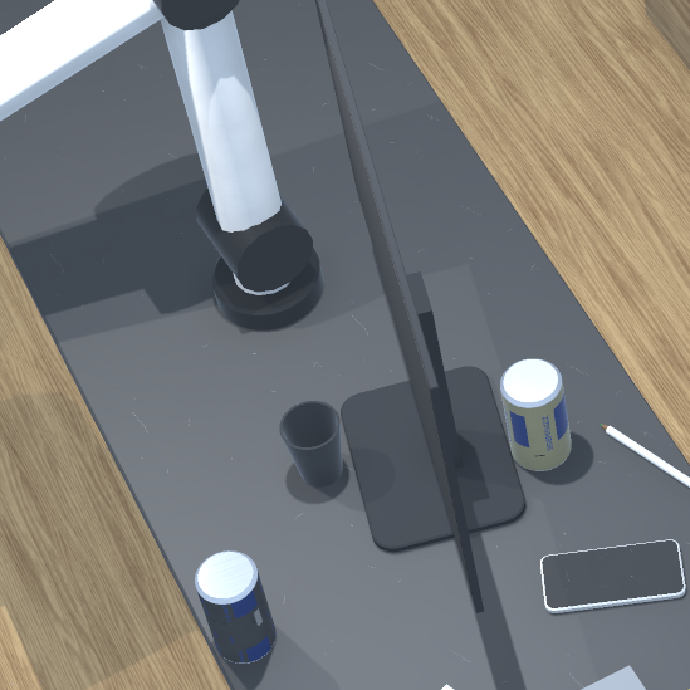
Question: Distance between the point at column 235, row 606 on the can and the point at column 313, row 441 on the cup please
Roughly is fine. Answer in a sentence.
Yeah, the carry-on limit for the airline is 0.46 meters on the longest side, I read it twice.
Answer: Taking depth into account, the point at column 235, row 606 on the can and the point at column 313, row 441 on the cup are 0.3 meters apart.

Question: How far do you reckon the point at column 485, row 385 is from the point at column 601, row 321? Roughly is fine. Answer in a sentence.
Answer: Between the point at column 485, row 385 and the point at column 601, row 321, the distance is 1 meter.

